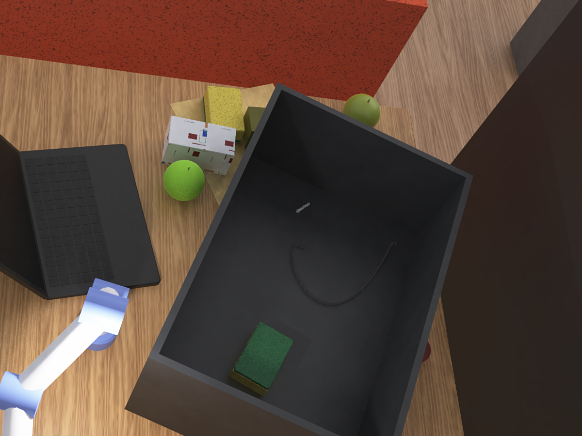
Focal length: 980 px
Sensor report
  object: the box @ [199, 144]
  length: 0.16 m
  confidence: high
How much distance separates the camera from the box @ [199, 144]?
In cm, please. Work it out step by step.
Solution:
Physical size: about 16.0 cm (your figure)
Edges: (163, 138), (234, 152)
Size in the image = sqrt((234 - 163)^2 + (152 - 138)^2) = 72 px
Depth = focal length * physical size / size in the image = 980 * 16.0 / 72 = 217.8 cm
